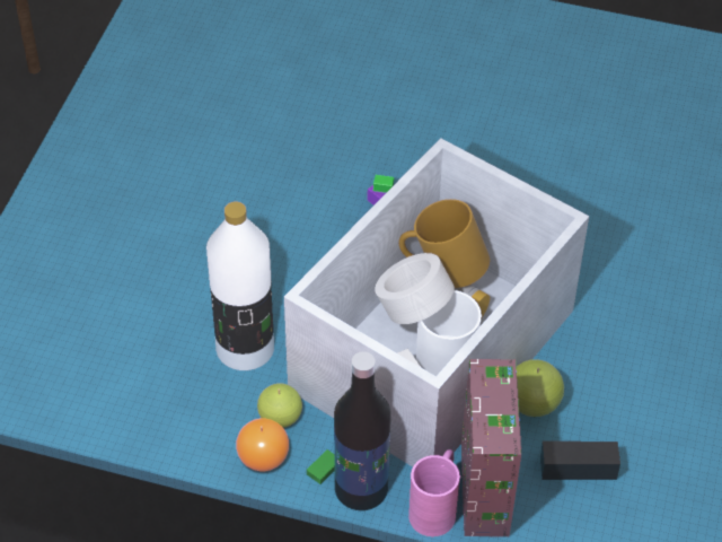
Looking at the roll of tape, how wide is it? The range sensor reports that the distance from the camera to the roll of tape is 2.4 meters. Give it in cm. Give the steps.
Distance ≈ 240.0 cm (given)
Edges: (383, 304), (445, 273)
Apparent size = √((445 − 383)² + (304 − 273)²) = 69 px
Focal length ≈ 1690 px
Real size = distance × apparent size ÷ focal length = 240.0 × 69 ÷ 1690 = 9.8 cm
